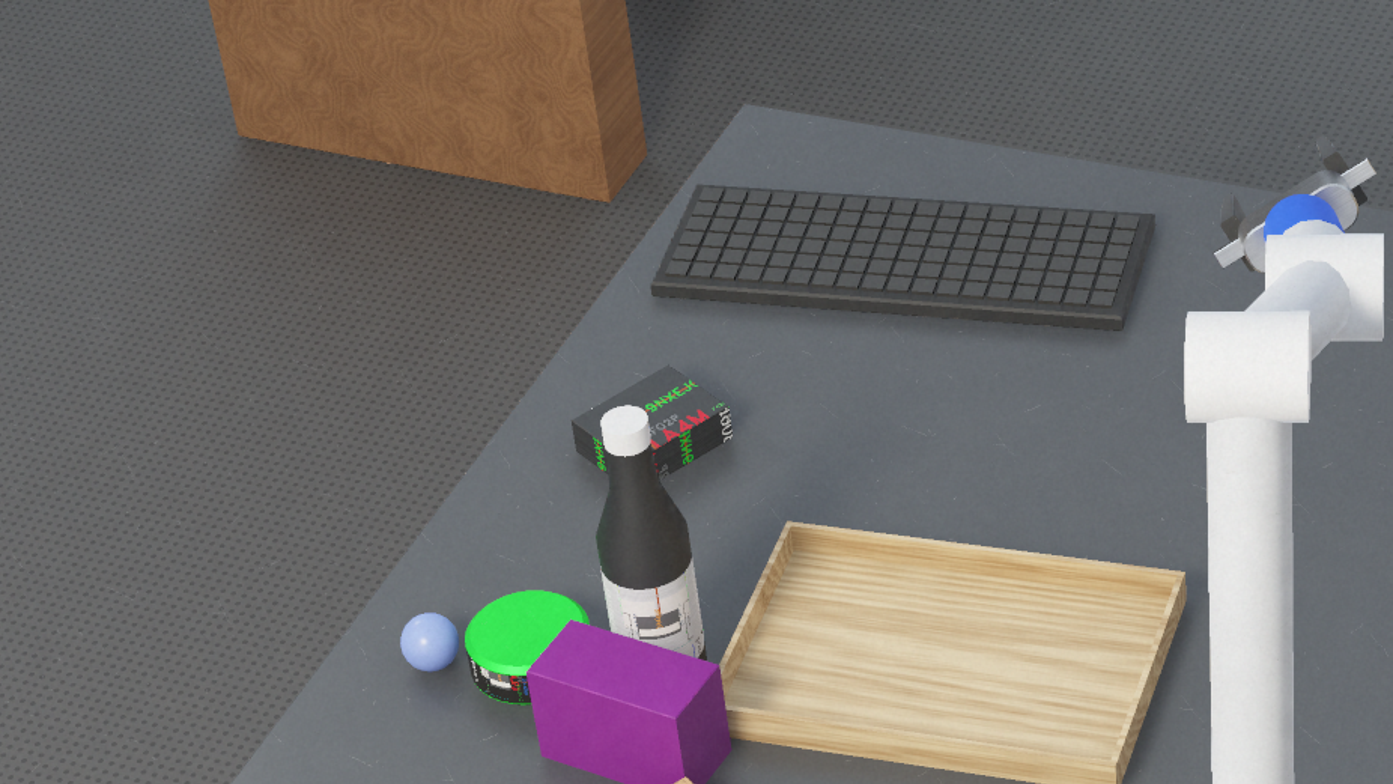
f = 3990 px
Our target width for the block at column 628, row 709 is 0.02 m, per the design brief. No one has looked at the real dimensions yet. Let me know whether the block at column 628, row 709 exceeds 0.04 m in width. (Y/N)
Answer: Y
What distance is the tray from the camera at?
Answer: 2.66 m
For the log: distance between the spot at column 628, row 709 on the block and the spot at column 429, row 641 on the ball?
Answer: 0.19 m
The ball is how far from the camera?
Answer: 2.69 m
